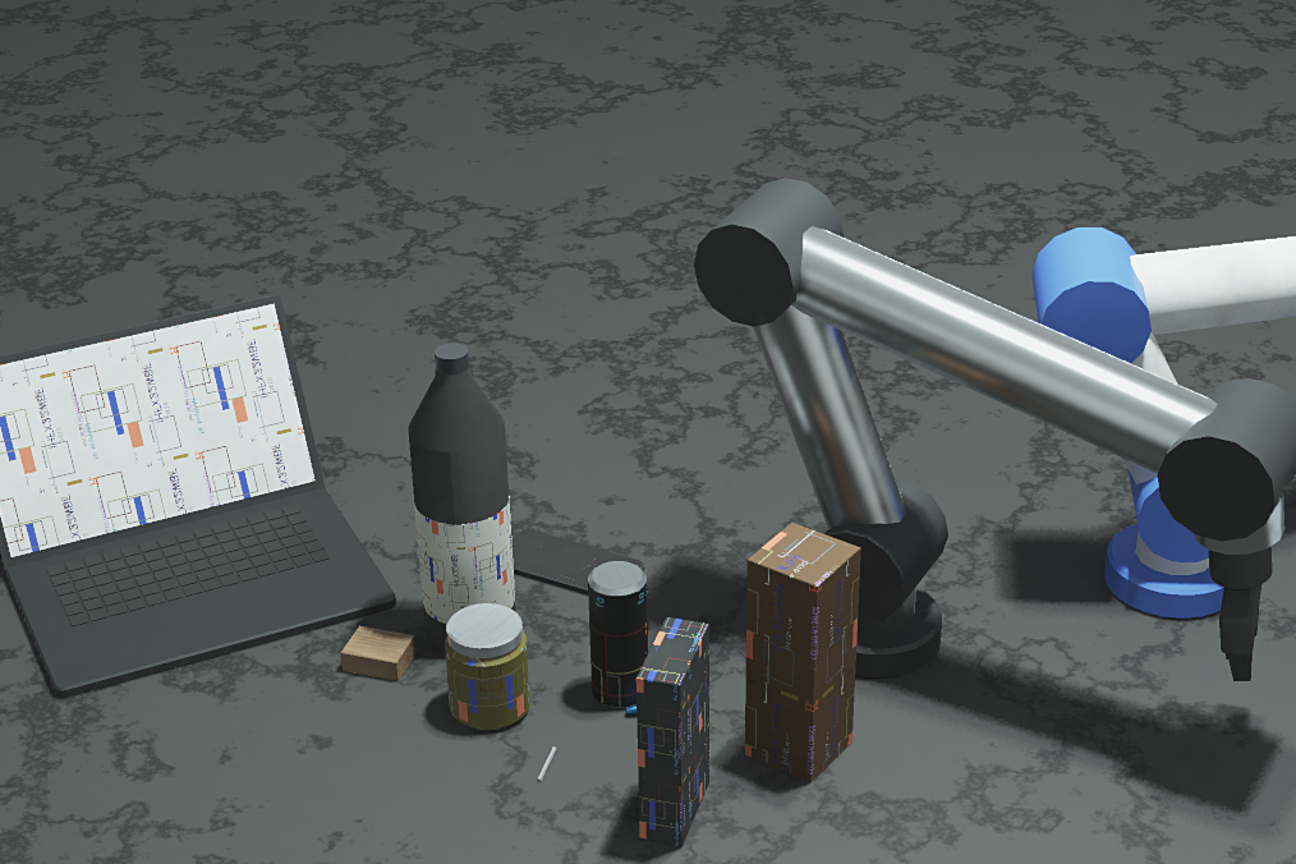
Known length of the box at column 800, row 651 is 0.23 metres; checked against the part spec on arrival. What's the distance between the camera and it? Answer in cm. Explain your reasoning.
True size = 23.0 cm (your figure)
Endpoints: (794, 775), (805, 528)
Size in the image = √((805 - 794)² + (775 - 528)²) = 247 px
Focal length ≈ 2300 px
Distance = focal length × true size / size in the image = 2300 × 23.0 / 247 = 214.2 cm
